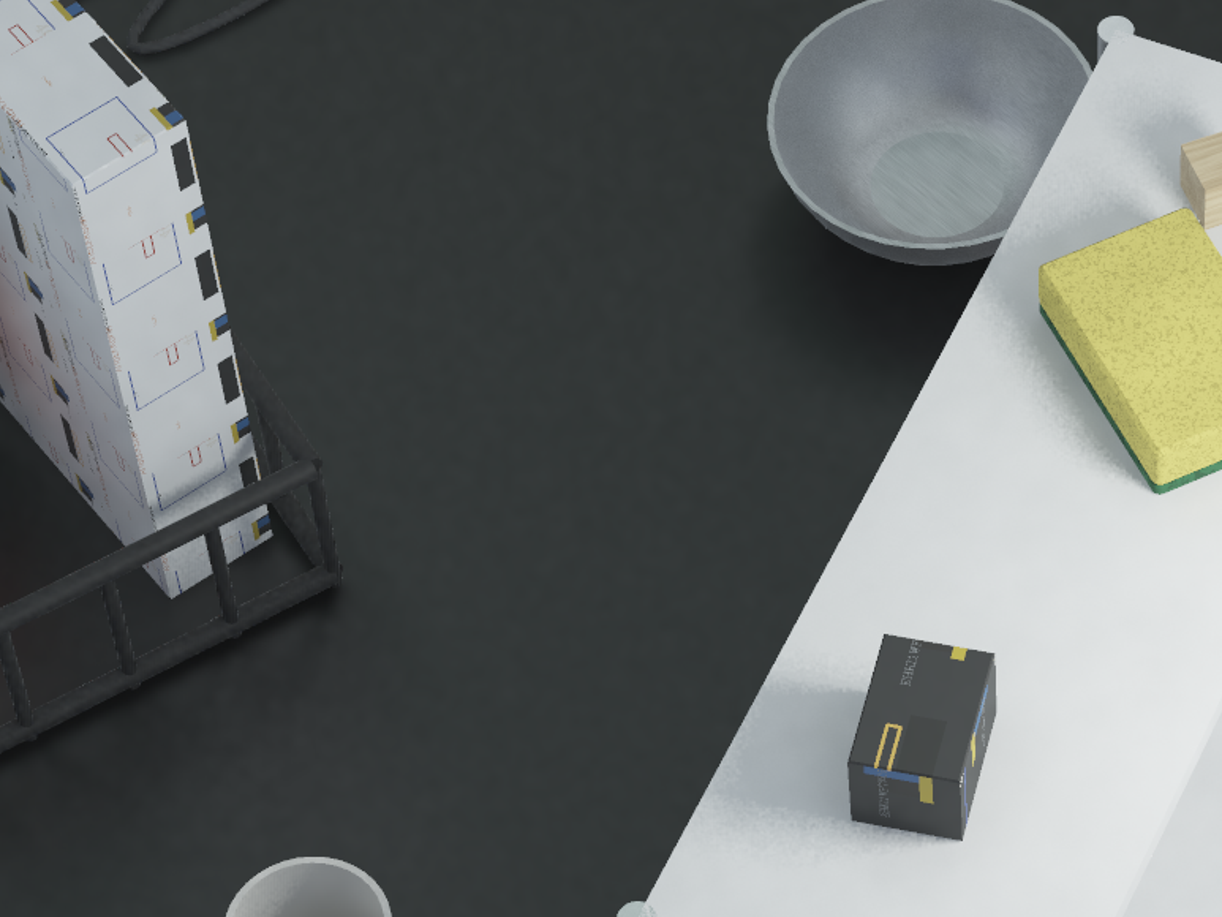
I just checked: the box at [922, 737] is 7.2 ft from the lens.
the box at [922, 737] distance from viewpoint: 7.2 ft
